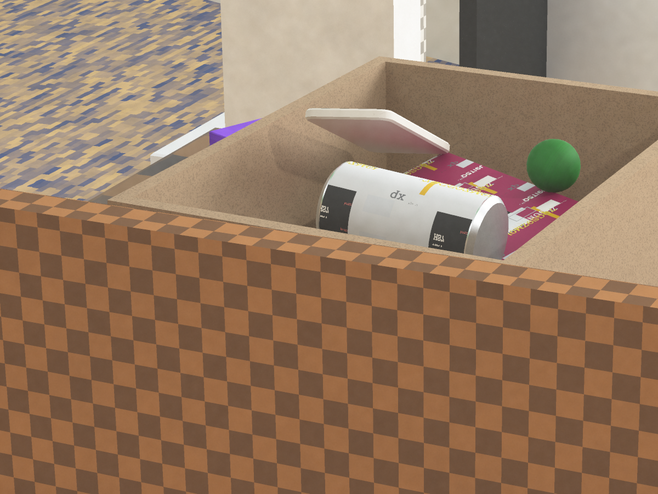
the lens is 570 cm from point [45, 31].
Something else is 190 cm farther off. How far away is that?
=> 760 cm
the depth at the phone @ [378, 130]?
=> Around 159.7 cm
